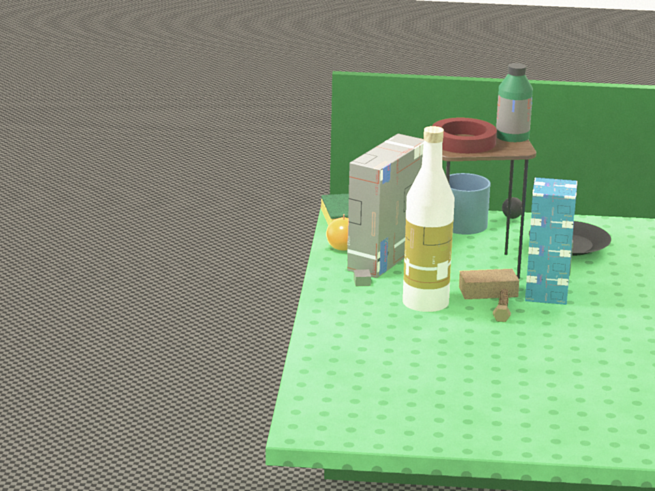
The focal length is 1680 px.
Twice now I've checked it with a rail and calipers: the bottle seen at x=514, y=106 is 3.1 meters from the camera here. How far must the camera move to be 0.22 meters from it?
2.88 meters
